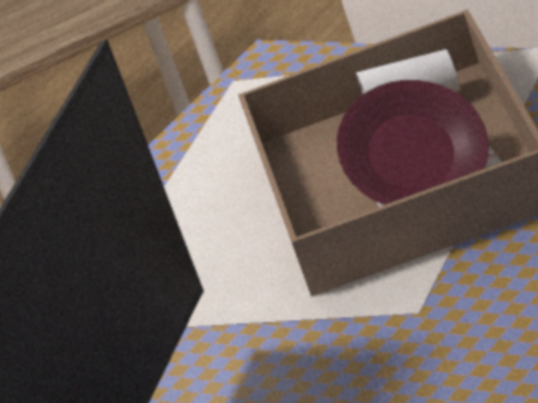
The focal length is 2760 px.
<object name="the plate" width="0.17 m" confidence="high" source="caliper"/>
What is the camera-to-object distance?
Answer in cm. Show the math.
Actual size ≈ 17.0 cm (your figure)
Edges: (338, 160), (476, 111)
Apparent size = √((476 − 338)² + (160 − 111)²) = 146 px
Distance = focal length × actual size / apparent size = 2760 × 17.0 / 146 = 321.4 cm
